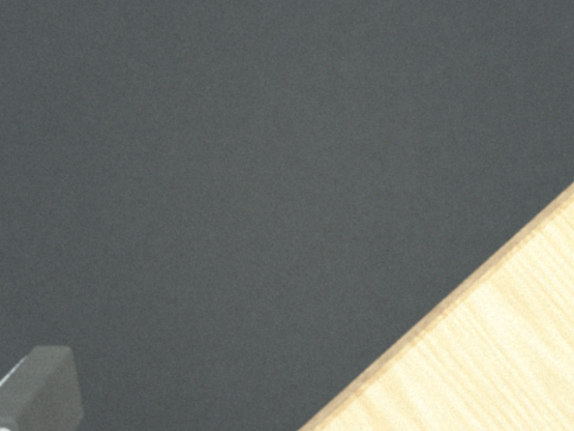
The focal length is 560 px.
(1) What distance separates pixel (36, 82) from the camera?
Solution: It's 1198 mm away.
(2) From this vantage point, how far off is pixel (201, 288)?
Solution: Around 1107 mm.
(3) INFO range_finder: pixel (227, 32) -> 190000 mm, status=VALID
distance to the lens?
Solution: 190000 mm can't be right. It looks like about 1225 mm.
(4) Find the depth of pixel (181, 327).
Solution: 1091 mm.
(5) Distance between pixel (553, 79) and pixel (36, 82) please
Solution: About 1125 mm apart.
